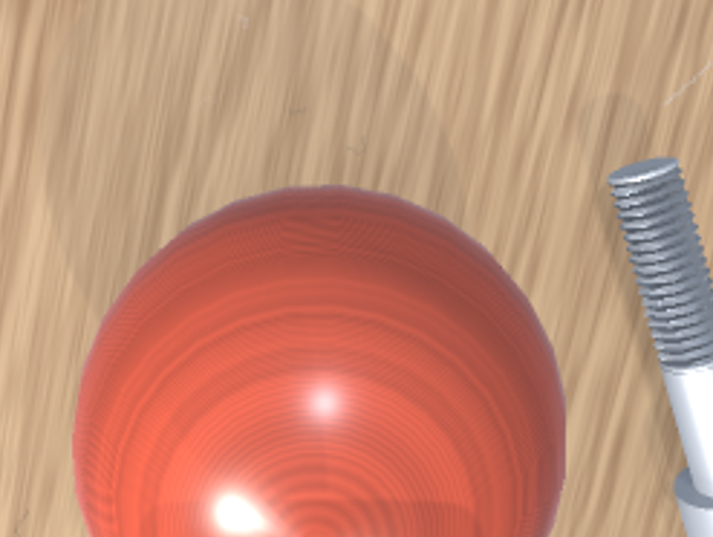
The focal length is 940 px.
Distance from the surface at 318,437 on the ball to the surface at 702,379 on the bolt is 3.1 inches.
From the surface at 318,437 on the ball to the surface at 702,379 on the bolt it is 3.1 inches.
